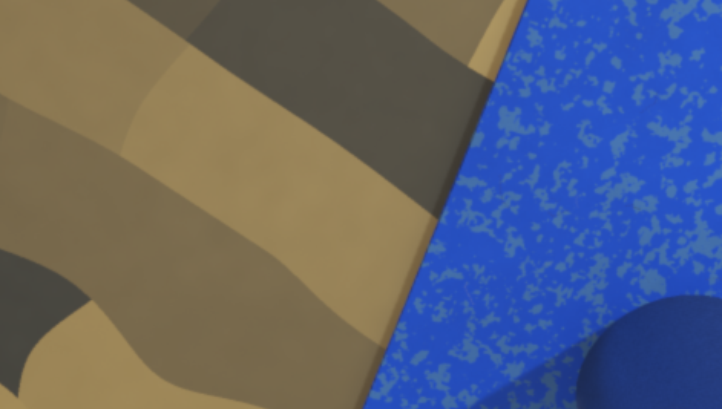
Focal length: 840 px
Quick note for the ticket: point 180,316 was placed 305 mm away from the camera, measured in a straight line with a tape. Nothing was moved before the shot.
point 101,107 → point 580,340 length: 183 mm
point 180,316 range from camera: 305 mm
